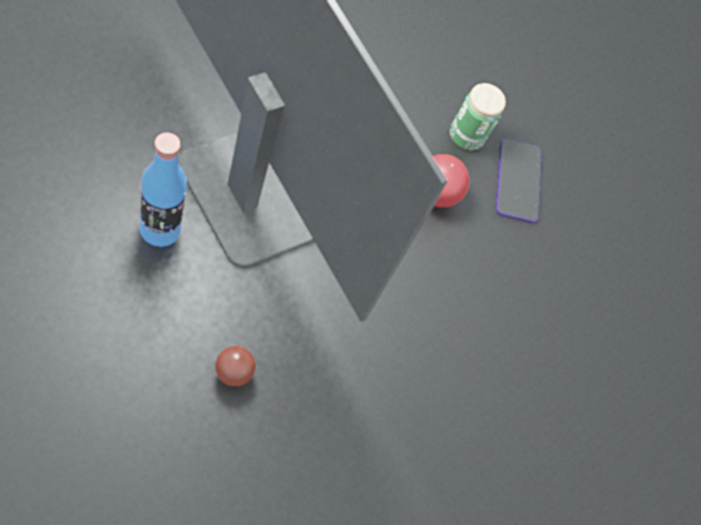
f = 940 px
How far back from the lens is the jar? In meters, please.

1.54 m

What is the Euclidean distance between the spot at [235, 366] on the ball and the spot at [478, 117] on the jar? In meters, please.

0.58 m

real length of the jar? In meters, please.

0.12 m

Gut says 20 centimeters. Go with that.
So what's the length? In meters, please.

0.12 m

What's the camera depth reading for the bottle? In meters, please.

1.28 m

